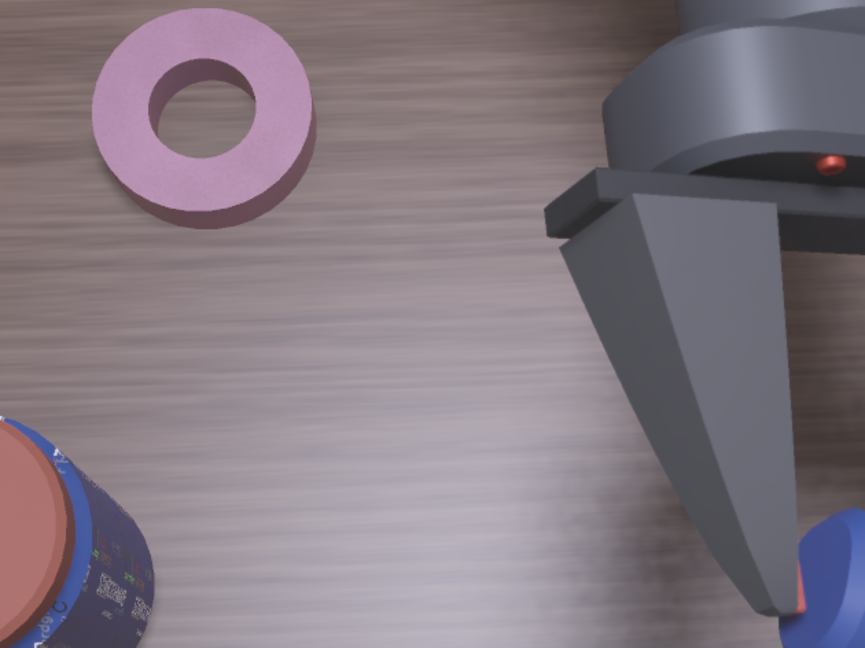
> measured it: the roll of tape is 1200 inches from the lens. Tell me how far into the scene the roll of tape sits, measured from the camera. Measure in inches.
I think there's been a mix-up: it looks like 24.6 inches, not 1200 inches.
